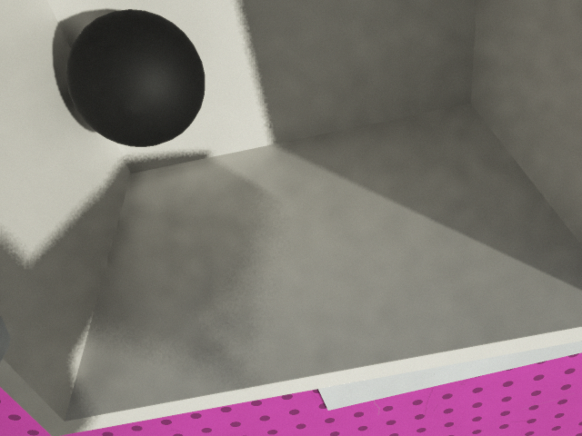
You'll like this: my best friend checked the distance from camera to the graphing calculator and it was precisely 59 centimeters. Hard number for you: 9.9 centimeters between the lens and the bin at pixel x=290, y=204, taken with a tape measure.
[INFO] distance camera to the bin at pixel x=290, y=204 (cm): 9.9
